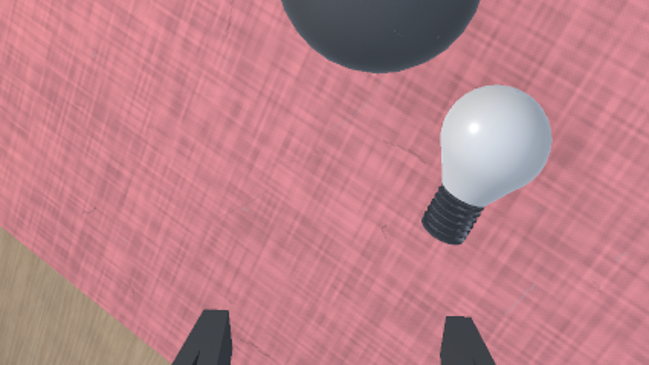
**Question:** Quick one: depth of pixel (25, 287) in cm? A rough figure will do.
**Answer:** ~137 centimeters

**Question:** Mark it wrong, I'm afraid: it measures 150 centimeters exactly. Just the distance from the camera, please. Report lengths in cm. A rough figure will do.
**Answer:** 150 centimeters

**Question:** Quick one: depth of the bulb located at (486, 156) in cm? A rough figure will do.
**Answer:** ~23 centimeters

